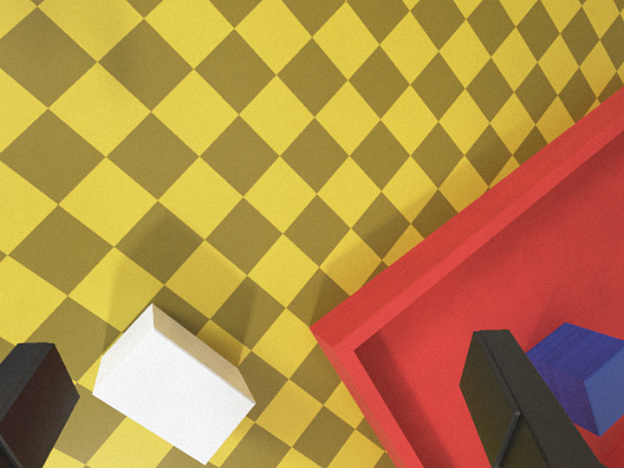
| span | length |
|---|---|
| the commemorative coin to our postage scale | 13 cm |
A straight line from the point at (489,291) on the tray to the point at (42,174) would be 24.3 cm long.
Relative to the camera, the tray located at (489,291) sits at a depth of 25.5 cm.
